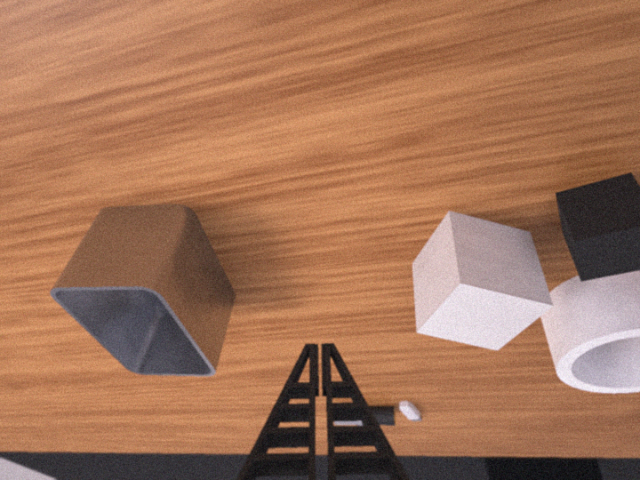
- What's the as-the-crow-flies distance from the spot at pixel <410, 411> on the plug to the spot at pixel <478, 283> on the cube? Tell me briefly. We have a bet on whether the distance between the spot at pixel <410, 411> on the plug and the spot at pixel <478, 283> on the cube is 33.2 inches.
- Roughly 11.9 inches.
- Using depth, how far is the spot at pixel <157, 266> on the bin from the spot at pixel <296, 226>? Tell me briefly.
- Somewhere around 3.6 inches.
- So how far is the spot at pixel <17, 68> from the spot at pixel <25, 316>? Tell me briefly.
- Around 11.4 inches, point to point.
